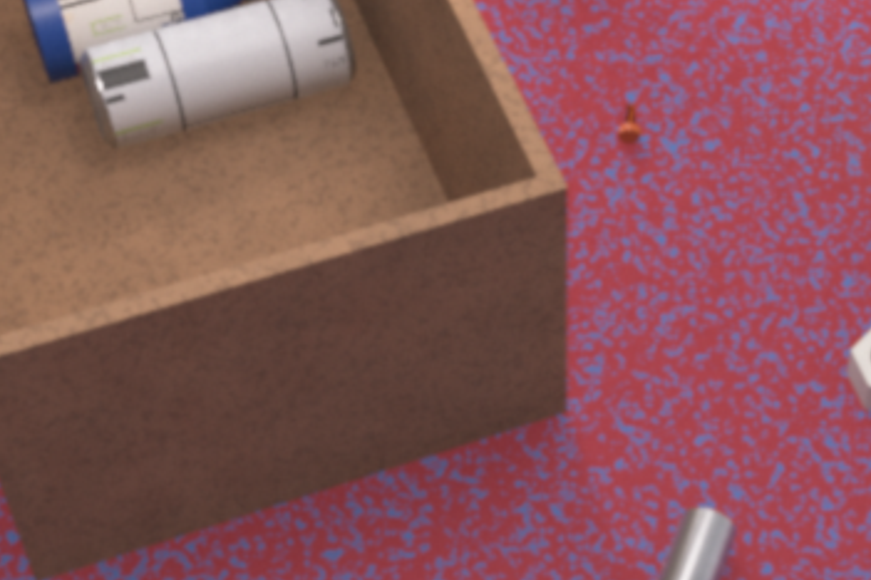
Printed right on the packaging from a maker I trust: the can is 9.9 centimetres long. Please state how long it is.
9.9 centimetres.

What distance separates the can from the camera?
86.8 centimetres.

